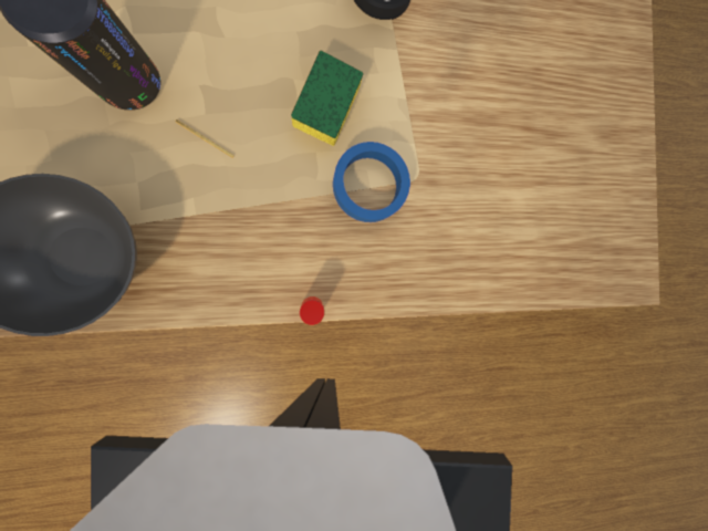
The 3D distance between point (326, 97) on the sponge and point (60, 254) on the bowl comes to 36 cm.
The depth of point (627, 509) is 123 cm.
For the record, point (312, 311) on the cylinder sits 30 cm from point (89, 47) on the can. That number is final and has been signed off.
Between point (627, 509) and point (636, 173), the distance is 153 cm.
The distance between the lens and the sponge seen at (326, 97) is 32 cm.
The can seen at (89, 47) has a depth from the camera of 23 cm.
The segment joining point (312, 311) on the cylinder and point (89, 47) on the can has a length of 30 cm.
